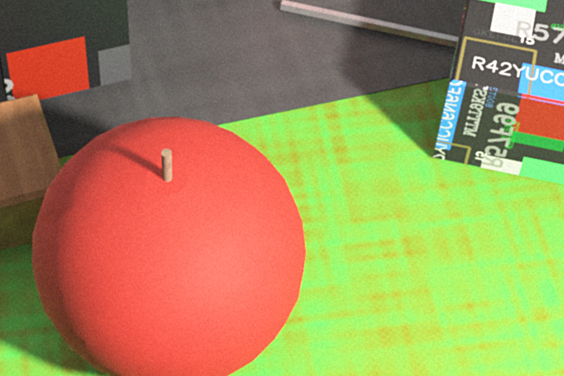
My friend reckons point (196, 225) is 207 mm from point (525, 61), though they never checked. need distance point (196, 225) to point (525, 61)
about 125 mm

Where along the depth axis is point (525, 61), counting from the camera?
about 414 mm

